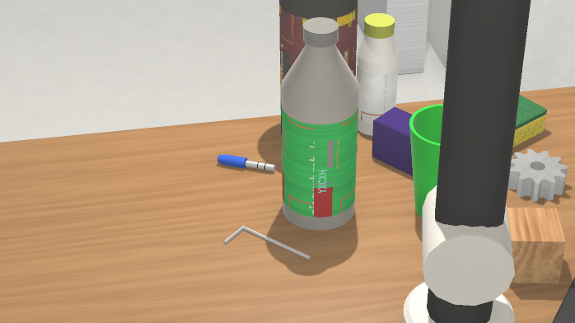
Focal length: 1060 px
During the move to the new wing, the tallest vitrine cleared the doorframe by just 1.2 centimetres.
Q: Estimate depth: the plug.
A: Approx. 103.6 centimetres.
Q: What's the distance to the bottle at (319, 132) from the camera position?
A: Approx. 90.7 centimetres.
